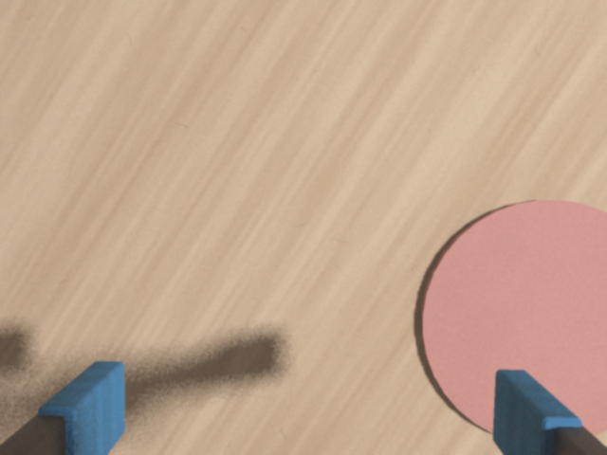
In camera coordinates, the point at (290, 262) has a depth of 211 millimetres.
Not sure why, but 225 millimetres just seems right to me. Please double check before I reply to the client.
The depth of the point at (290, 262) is 211 millimetres.
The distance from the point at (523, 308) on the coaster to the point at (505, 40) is 100 millimetres.
